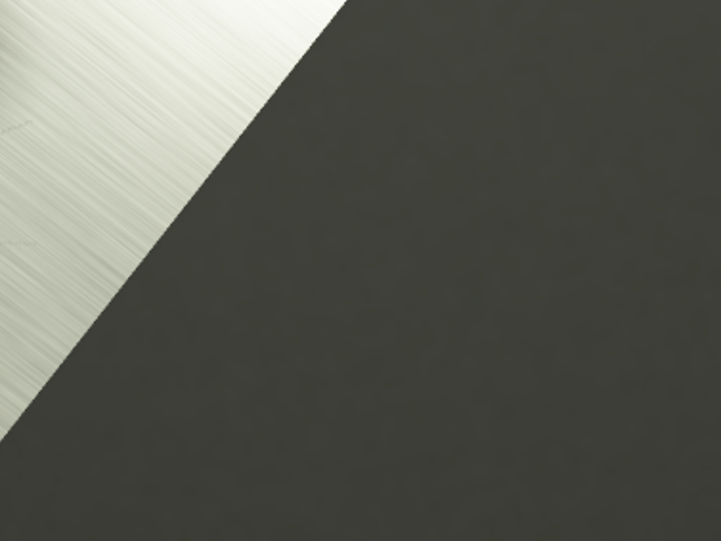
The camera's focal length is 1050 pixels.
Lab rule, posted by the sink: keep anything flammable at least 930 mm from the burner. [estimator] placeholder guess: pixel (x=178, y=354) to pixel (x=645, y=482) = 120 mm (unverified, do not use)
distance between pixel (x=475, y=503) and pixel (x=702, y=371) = 60 mm
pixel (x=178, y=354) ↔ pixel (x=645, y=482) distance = 111 mm
